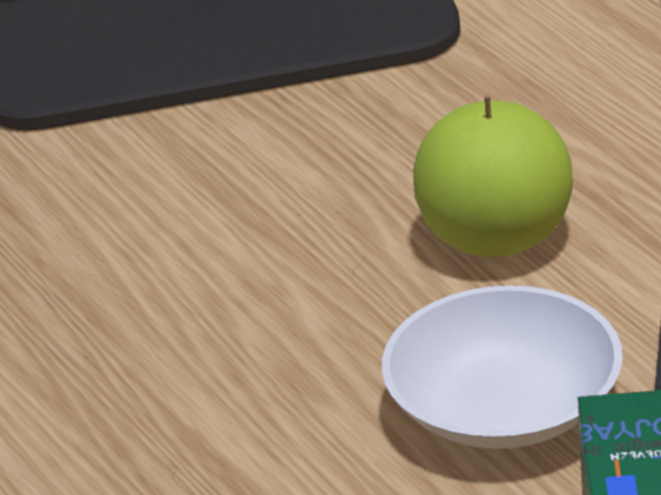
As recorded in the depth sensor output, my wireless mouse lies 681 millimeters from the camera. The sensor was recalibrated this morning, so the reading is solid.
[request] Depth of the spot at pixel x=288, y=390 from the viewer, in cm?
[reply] approximately 112.1 centimeters
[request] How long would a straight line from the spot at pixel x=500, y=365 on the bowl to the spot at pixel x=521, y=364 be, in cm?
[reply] approximately 0.8 centimeters
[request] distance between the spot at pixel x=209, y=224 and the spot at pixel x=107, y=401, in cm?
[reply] approximately 11.9 centimeters
